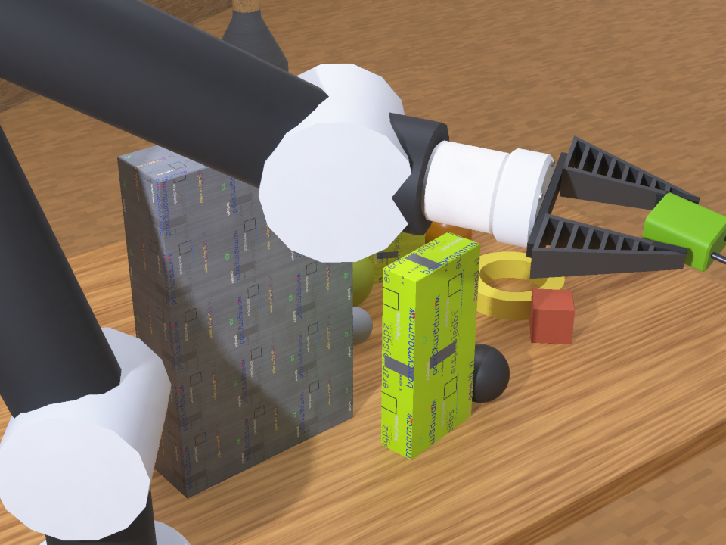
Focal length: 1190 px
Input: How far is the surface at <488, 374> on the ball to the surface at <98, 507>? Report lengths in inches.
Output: 17.5 in
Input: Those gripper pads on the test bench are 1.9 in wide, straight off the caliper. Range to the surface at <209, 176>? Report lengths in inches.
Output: 36.3 in
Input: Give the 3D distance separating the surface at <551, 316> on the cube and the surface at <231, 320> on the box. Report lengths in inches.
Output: 15.6 in
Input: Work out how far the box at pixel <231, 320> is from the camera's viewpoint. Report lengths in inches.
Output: 39.2 in
